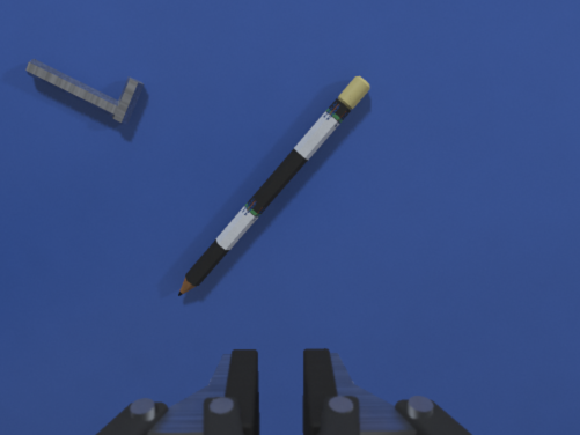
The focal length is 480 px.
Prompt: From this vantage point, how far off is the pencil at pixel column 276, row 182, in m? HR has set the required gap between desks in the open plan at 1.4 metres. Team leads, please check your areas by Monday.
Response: 0.204 metres.

